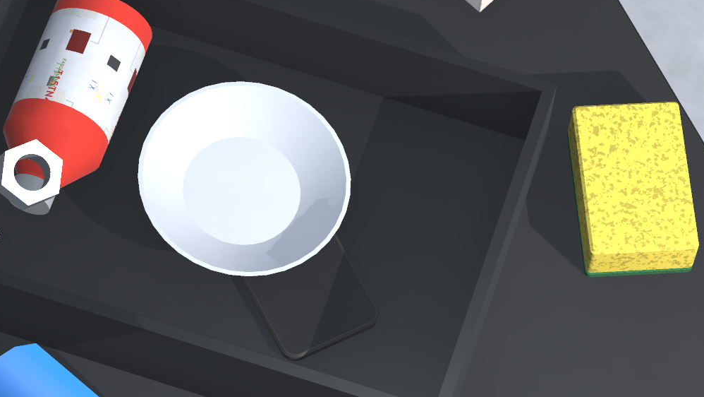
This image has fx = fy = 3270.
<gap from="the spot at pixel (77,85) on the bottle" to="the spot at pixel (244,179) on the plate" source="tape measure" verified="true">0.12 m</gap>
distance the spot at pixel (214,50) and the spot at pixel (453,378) 0.3 m
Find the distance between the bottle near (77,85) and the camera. 2 m
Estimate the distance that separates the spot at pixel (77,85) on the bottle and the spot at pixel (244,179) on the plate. 0.12 m
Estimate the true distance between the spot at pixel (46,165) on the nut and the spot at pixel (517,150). 0.3 m
